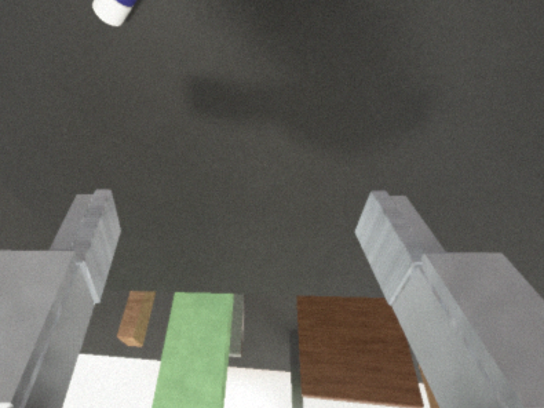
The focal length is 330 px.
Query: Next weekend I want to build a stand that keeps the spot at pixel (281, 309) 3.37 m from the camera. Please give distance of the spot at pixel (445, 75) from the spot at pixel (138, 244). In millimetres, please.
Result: roughly 336 millimeters
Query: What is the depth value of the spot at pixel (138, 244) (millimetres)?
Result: That's 377 millimeters.
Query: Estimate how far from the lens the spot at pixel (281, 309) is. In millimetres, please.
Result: Approximately 2719 millimeters.
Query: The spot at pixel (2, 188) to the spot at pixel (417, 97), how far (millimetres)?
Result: Looks like 2092 millimeters.
